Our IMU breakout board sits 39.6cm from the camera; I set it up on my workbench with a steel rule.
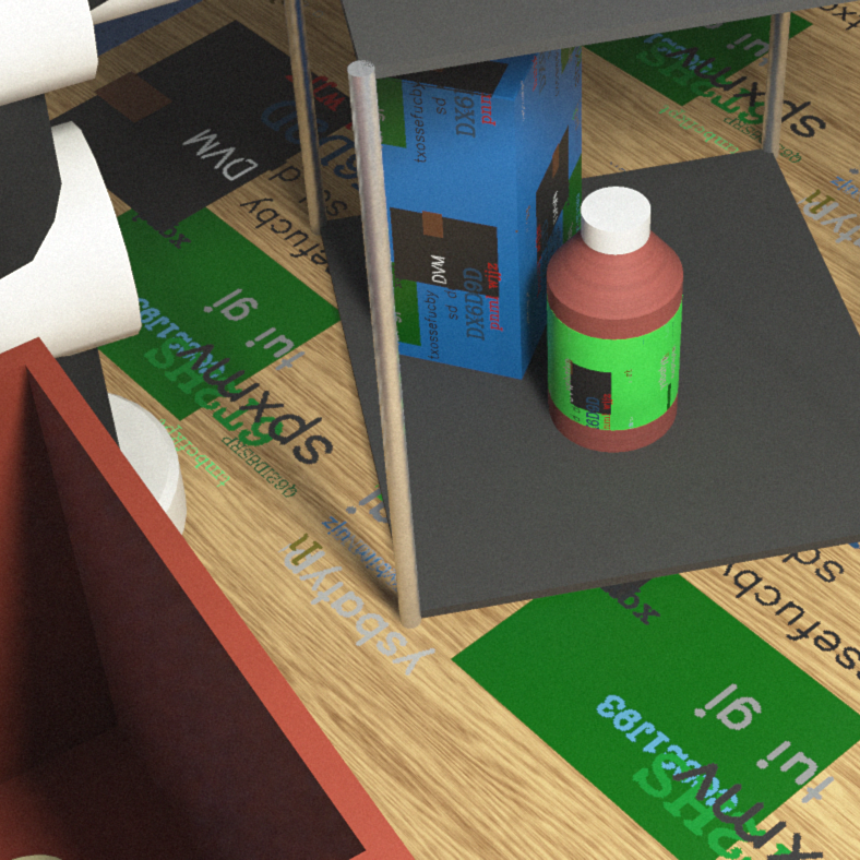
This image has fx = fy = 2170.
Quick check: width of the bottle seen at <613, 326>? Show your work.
Distance ≈ 96.7 cm
Opposite edges: (547, 319), (680, 319)
Span in the image = 680 - 547 = 133 px
Actual span = distance * span in the image / focal length = 96.7 * 133 / 2170 = 5.9 cm
